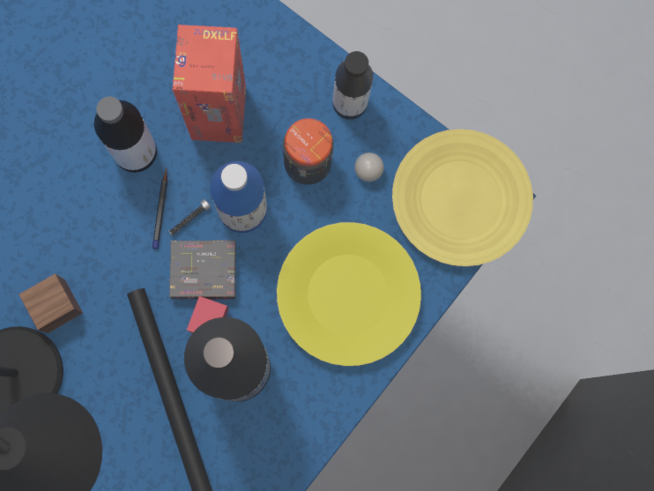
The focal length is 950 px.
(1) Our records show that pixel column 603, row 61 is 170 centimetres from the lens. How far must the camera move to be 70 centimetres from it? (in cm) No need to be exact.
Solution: 100 centimetres.
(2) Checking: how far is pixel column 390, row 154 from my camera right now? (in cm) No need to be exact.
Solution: About 101 centimetres.
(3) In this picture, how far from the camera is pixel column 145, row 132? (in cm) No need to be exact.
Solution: About 93 centimetres.
